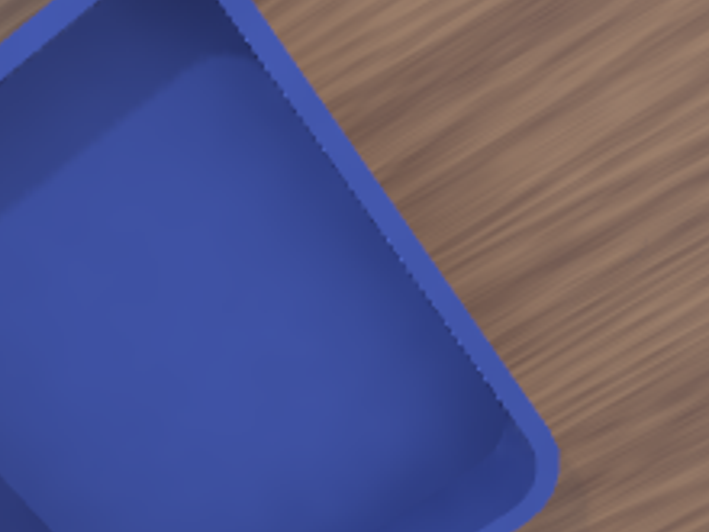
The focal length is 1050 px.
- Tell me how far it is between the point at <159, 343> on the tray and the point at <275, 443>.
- Around 0.04m, point to point.
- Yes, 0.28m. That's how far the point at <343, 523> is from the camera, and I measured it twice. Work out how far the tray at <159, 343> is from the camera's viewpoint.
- It's 0.259m away.
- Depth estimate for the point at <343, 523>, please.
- Depth: 0.28m.
